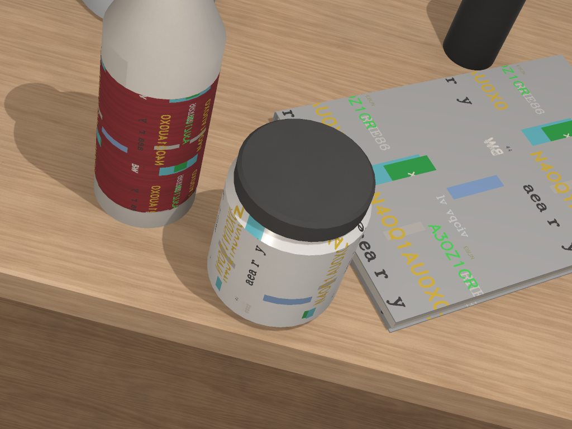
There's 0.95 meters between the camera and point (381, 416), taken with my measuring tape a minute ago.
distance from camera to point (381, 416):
0.95 meters
